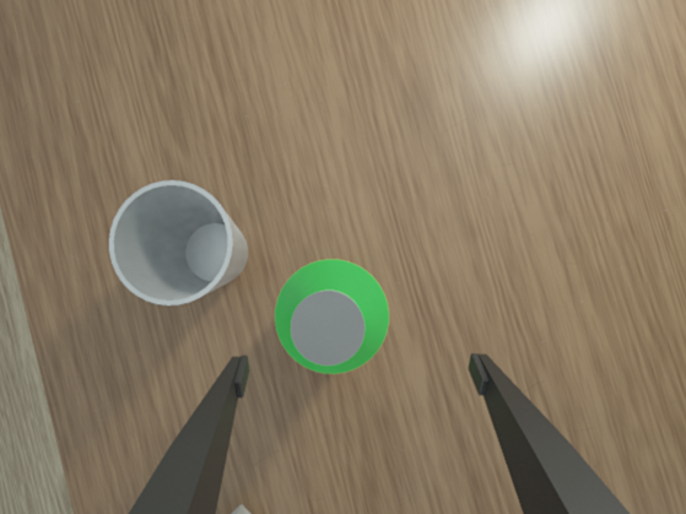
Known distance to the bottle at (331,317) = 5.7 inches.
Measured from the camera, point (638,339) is 11.9 inches away.
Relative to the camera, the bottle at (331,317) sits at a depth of 5.7 inches.
